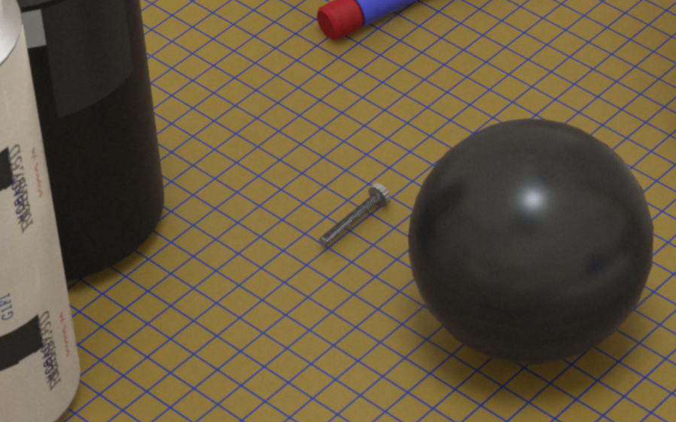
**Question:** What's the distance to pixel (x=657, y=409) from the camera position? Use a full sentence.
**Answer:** The distance between the lens and pixel (x=657, y=409) is 731mm.

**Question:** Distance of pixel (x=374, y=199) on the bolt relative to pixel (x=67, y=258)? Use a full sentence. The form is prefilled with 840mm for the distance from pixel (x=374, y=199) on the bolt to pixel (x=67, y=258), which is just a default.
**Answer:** The Euclidean distance from pixel (x=374, y=199) on the bolt to pixel (x=67, y=258) measures 93mm.

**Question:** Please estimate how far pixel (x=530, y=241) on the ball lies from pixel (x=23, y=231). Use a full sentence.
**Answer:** From pixel (x=530, y=241) on the ball to pixel (x=23, y=231) it is 131mm.

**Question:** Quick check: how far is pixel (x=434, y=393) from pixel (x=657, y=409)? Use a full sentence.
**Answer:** In the real scene, pixel (x=434, y=393) and pixel (x=657, y=409) are separated by 61mm, point to point.

